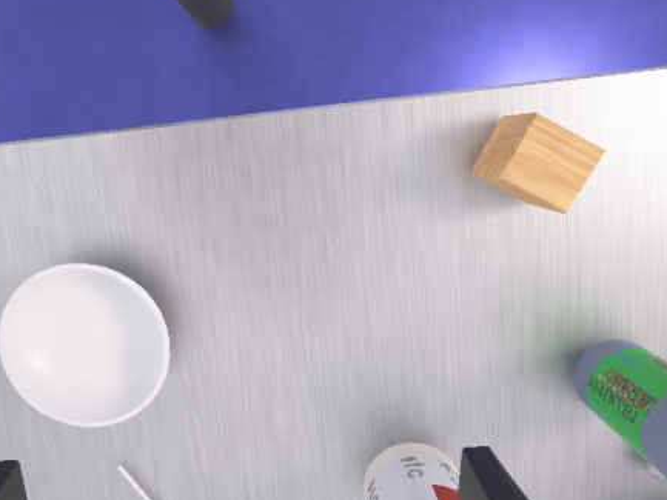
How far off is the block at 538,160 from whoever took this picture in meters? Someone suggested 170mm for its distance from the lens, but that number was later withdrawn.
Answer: 0.264 m
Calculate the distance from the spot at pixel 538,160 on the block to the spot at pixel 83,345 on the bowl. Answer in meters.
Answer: 0.288 m
